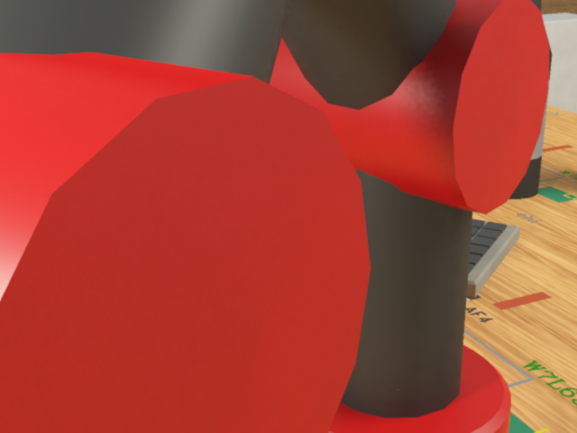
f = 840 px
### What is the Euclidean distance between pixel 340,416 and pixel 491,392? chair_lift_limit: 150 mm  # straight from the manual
83 mm.

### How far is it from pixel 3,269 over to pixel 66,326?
13 mm.

